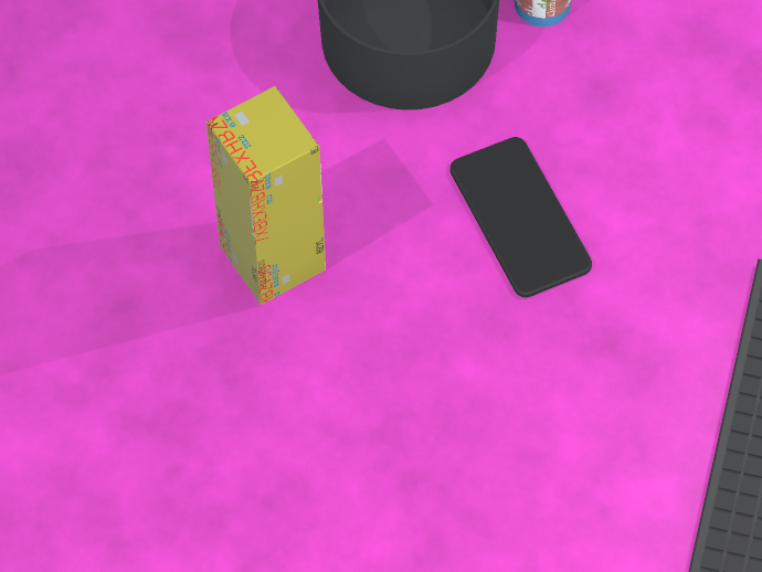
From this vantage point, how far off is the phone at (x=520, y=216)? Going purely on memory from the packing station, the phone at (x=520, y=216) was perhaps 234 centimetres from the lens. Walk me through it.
Physical span ≈ 7.6 cm
Opposite edges: (485, 235), (556, 197)
Apparent span = √((556 - 485)² + (235 - 197)²) = 81 px
Focal length ≈ 2940 px
Distance = focal length × physical span / apparent span = 2940 × 7.6 / 81 = 275.9 cm
